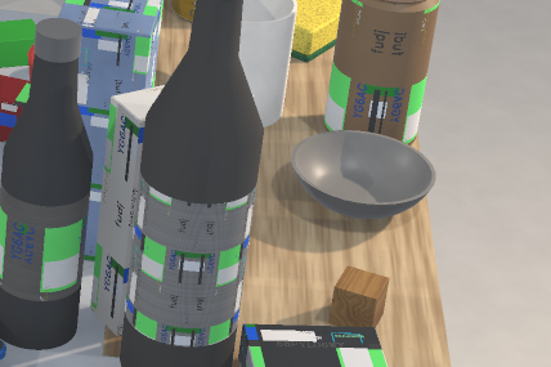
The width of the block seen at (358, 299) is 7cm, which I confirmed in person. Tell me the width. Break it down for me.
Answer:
True size = 7.0 cm, as given
No estimate is needed, so the answer is 7.0 cm.
